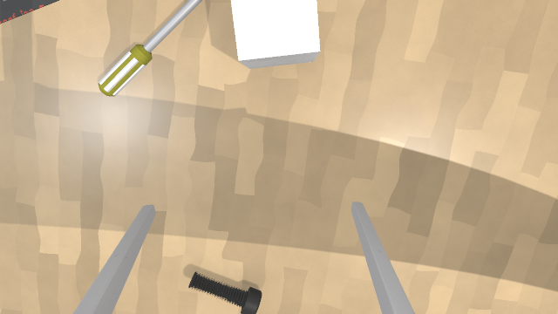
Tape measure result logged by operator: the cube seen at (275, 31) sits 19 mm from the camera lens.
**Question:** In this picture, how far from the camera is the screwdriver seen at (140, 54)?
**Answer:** It's 23 centimetres away.

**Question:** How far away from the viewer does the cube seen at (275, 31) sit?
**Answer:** It looks closer to 18.6 centimetres, so I'd double-check that 19 mm.

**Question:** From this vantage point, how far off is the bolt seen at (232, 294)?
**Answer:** Close to 27 centimetres.

